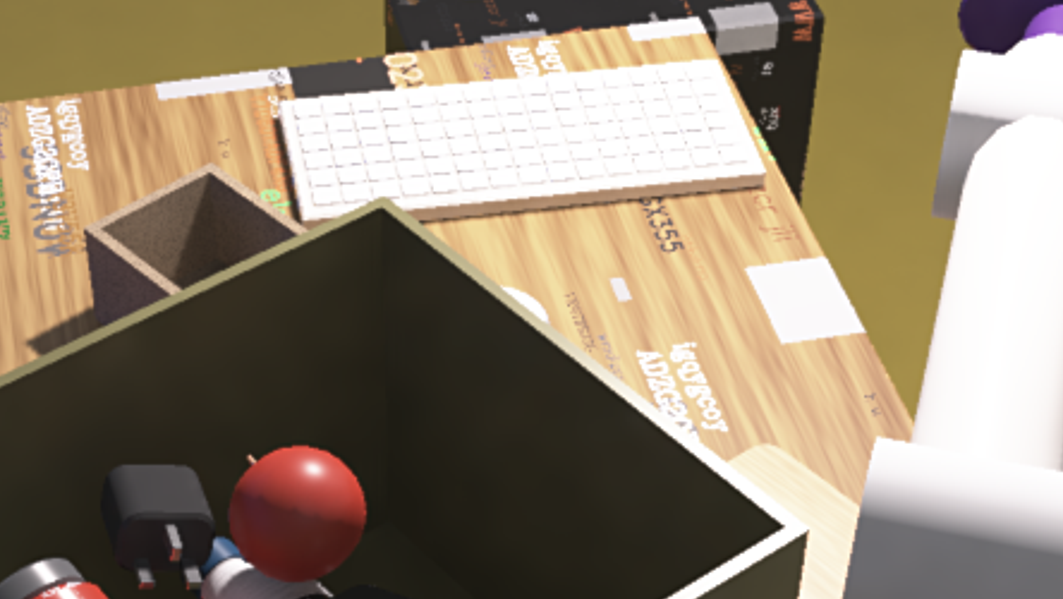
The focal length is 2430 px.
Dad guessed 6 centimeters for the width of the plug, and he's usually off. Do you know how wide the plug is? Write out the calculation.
Depth ≈ 111.4 cm
Endpoints: (106, 525), (214, 525)
Size in pixels = 214 - 106 = 108 px
Real size = depth × size in pixels / focal length = 111.4 × 108 / 2430 = 5.0 cm
